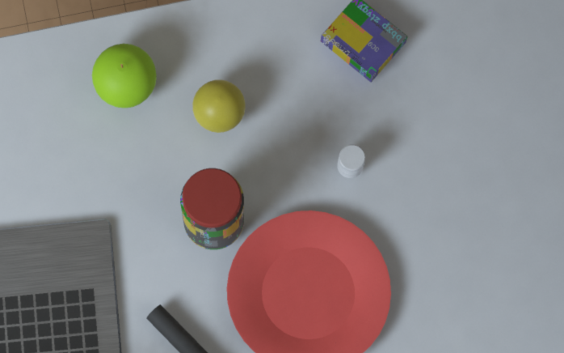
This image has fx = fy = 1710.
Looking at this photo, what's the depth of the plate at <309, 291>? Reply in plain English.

I'd estimate 2.13 m.

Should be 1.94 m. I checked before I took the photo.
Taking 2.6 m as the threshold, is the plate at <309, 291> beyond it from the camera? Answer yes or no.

No

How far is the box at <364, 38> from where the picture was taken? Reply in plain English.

Depth: 1.99 m.

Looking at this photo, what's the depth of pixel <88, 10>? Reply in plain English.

2.68 m from the camera.

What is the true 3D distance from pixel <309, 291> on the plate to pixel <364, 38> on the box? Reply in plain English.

I get 0.3 m.

